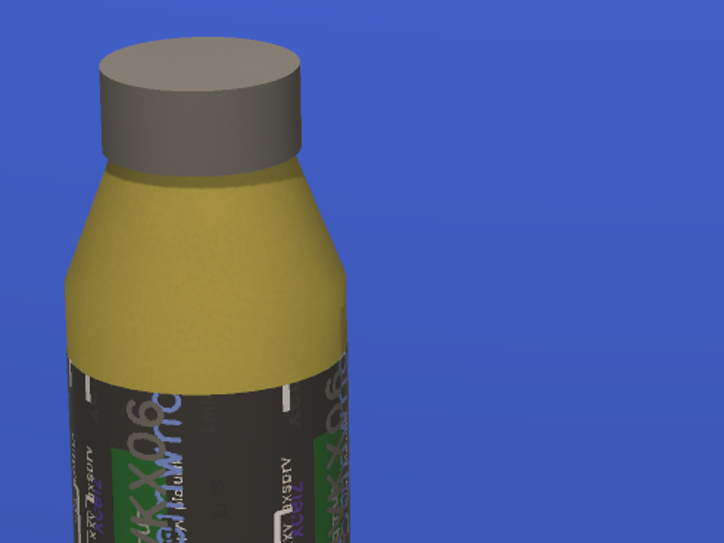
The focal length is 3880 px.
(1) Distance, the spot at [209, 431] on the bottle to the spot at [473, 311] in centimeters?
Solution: 32.1 cm
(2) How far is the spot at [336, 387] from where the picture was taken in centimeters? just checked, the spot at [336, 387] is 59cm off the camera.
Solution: 59 cm
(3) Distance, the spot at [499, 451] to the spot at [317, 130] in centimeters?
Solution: 8.8 cm
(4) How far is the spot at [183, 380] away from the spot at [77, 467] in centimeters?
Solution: 2.9 cm
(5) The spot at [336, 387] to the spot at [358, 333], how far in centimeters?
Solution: 31.2 cm
